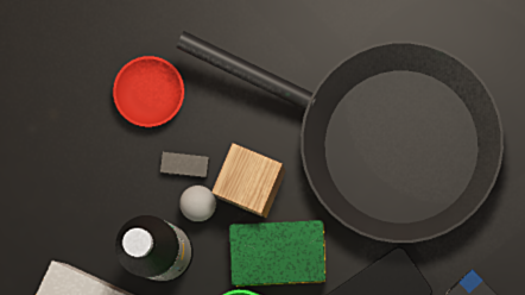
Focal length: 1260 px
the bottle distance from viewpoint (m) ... 1.37
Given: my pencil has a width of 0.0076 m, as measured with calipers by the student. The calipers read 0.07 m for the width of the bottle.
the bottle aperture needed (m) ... 0.07
